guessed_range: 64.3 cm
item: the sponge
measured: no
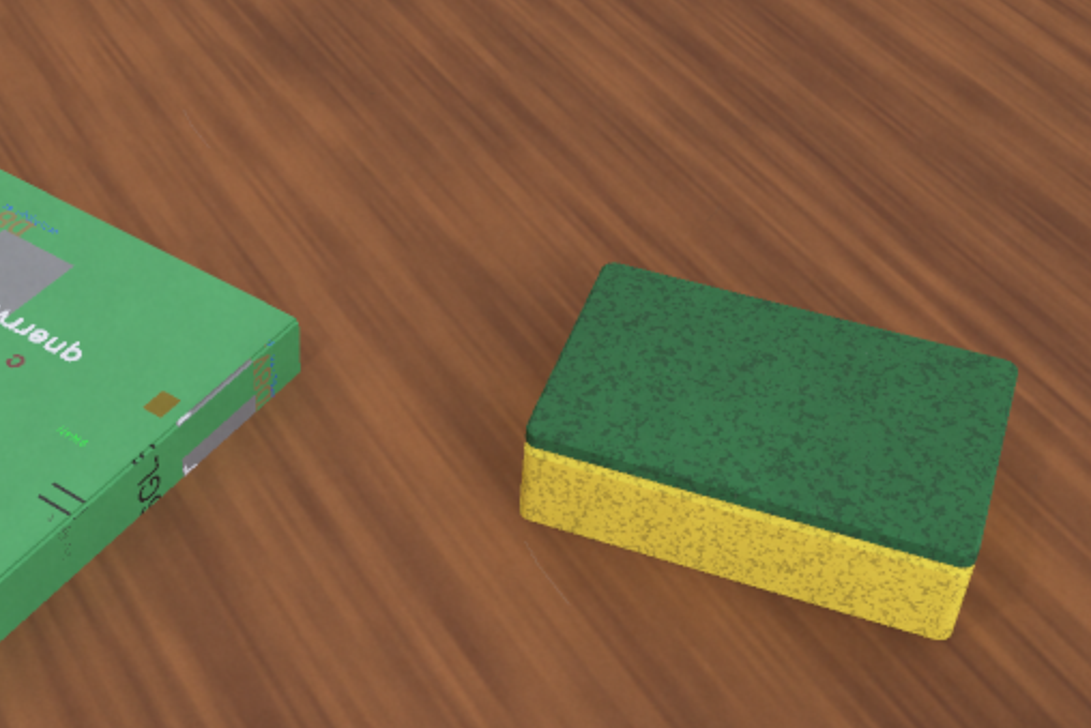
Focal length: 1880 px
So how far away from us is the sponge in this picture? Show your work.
Actual span ≈ 10.9 cm
Edge pixels: (550, 376), (989, 505)
Apparent span = √((989 − 550)² + (505 − 376)²) = 458 px
Depth = focal length × actual span ÷ apparent span = 1880 × 10.9 ÷ 458 = 44.7 cm
